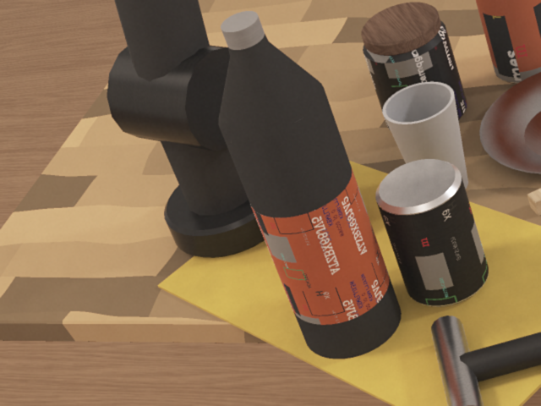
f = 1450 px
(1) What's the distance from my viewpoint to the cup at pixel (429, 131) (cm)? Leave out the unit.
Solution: 131.7
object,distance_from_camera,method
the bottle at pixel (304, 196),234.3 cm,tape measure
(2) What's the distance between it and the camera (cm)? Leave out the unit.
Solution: 234.3
